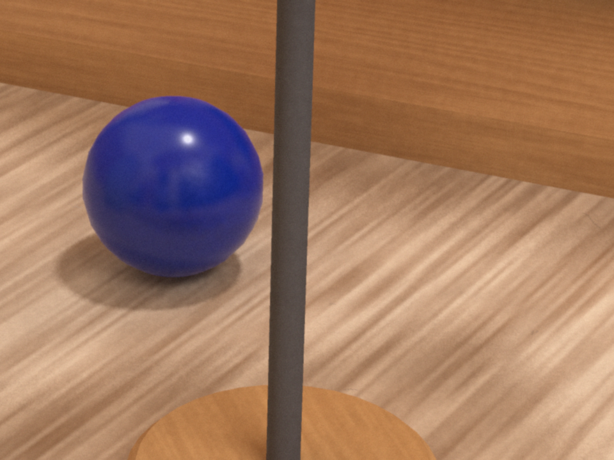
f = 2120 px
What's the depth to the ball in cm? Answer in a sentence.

The depth is 44.8 cm.

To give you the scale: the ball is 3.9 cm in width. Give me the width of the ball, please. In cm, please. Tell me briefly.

3.9 cm wide.

